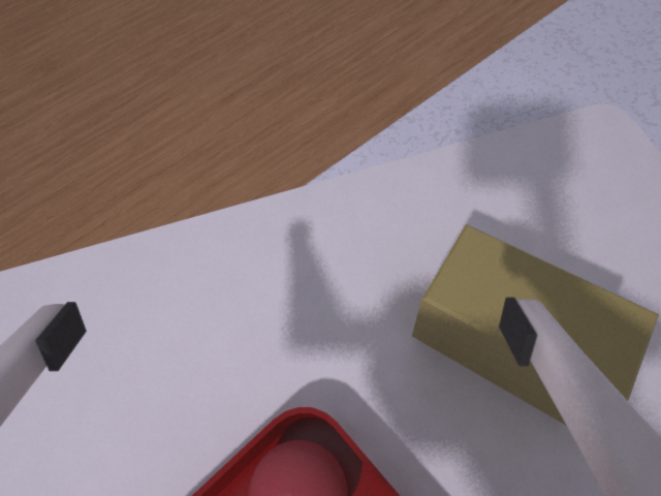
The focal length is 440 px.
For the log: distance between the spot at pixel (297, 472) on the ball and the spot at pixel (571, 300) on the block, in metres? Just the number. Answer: 0.132
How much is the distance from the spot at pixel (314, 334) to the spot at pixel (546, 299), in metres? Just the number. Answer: 0.121
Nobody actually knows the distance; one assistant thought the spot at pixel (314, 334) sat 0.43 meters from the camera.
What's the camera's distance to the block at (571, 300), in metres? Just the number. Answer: 0.184
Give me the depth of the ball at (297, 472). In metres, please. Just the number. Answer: 0.178
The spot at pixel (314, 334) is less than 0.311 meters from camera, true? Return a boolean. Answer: True
